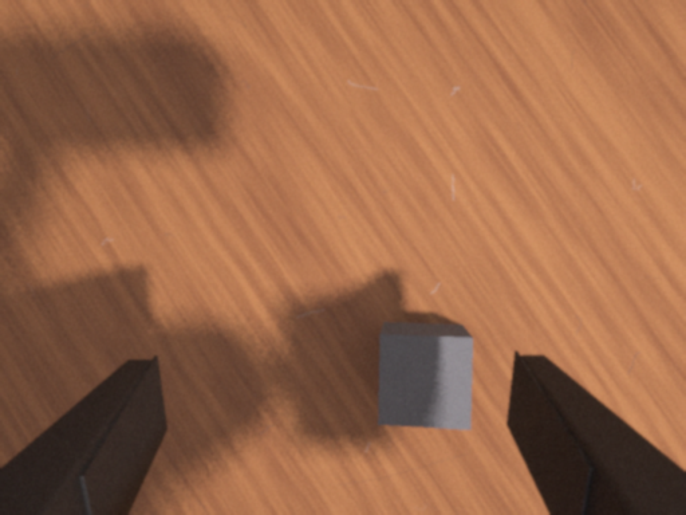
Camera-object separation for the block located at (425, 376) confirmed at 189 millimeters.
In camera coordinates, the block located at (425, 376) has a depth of 189 millimeters.
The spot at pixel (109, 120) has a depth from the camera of 234 millimeters.
